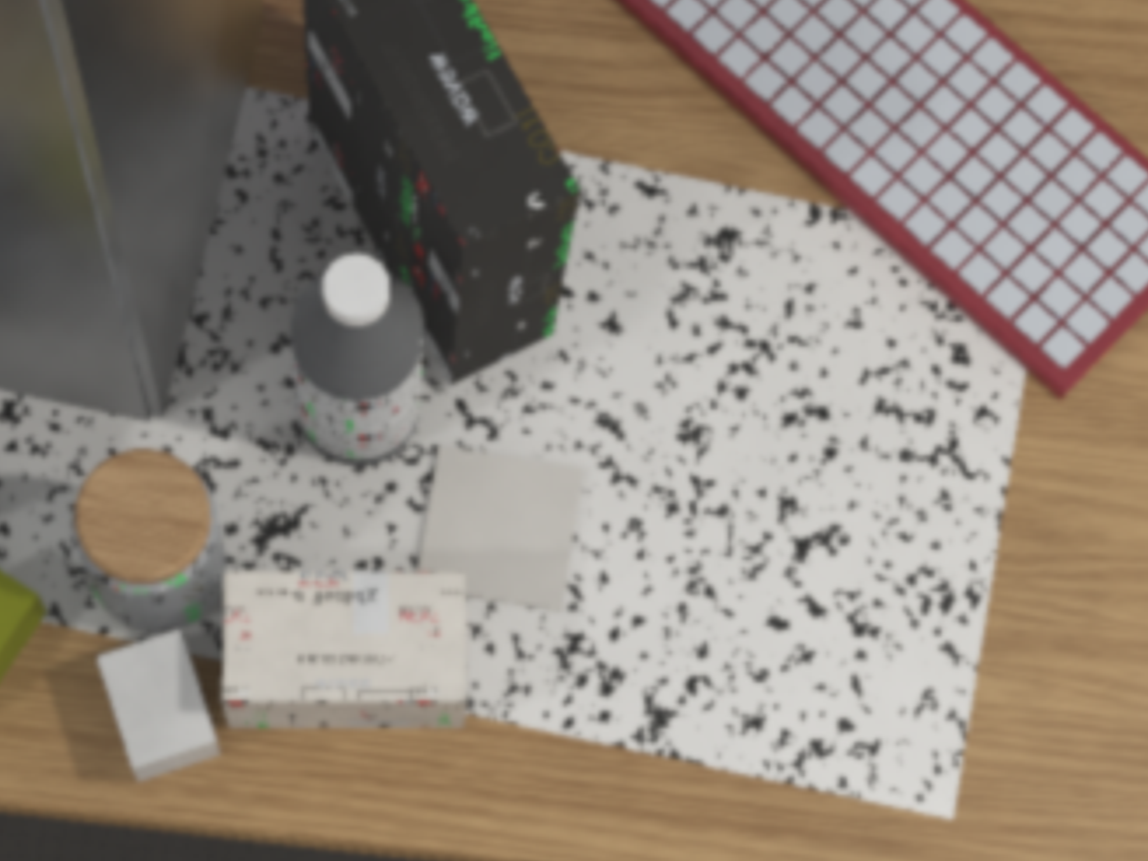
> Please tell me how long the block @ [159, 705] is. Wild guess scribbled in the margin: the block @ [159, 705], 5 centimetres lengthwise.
around 6 centimetres
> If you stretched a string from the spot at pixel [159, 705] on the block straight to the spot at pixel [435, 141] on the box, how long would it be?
around 32 centimetres
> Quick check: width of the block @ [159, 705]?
around 4 centimetres
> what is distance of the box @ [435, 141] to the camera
around 138 centimetres
